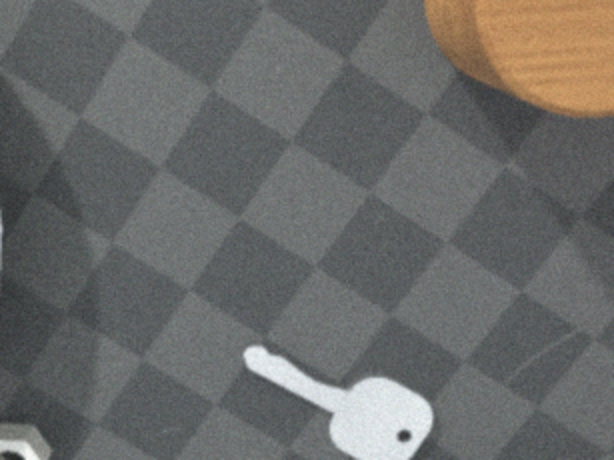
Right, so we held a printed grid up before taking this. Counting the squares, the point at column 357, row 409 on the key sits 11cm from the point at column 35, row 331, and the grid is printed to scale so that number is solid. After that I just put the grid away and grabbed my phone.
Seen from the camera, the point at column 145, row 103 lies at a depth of 25cm.
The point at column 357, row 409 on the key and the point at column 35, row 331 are 11cm apart.
